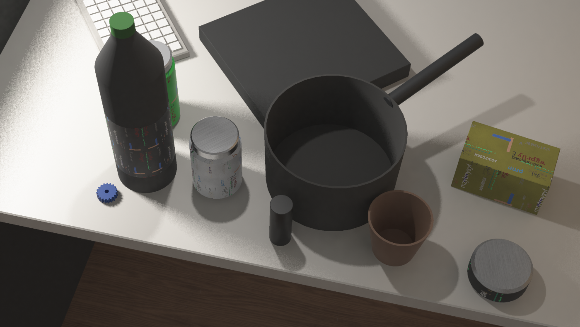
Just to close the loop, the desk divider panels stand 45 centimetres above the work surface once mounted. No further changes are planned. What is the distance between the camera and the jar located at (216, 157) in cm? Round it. 122
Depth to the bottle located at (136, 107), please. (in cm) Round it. 115
